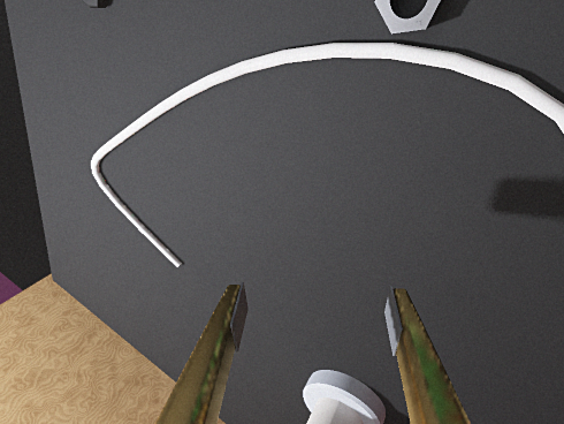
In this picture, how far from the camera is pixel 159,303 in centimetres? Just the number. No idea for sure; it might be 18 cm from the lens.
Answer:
45.9
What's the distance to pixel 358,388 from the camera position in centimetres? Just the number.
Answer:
31
